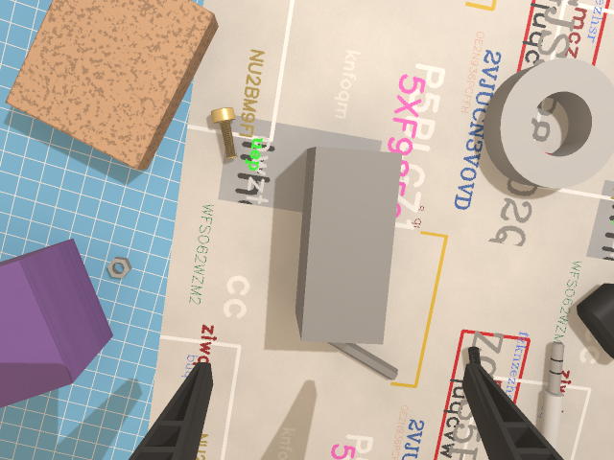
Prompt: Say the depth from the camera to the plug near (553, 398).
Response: approximately 273 millimeters

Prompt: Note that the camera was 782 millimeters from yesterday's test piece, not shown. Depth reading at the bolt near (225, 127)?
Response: approximately 237 millimeters

